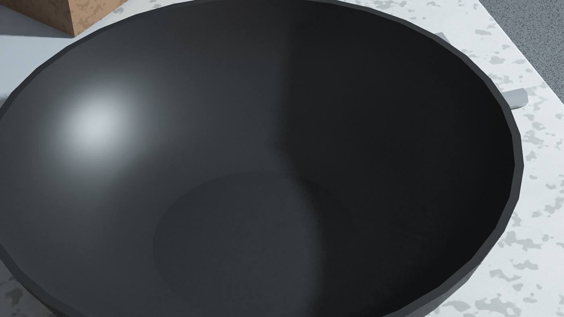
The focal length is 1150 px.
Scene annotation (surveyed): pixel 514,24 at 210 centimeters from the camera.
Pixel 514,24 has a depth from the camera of 210 centimeters.
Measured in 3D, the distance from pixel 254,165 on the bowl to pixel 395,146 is 5.5 centimeters.
